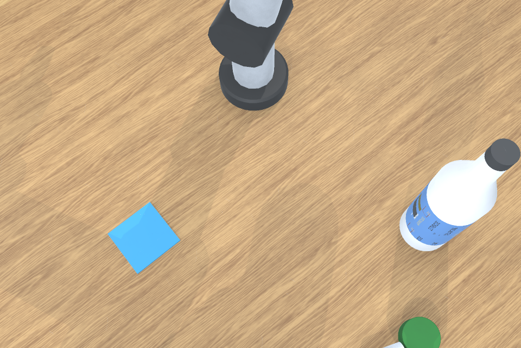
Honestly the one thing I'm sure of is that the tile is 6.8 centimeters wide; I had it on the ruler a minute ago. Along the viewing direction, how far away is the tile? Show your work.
Real span ≈ 6.8 cm (given)
Endpoints: (123, 253), (164, 221)
Span in pixels = sqrt((164 - 123)^2 + (253 - 221)^2) = 52 px
Focal length ≈ 520 px
Distance from the camera = focal length * real span / span in pixels = 520 * 6.8 / 52 = 68.0 cm
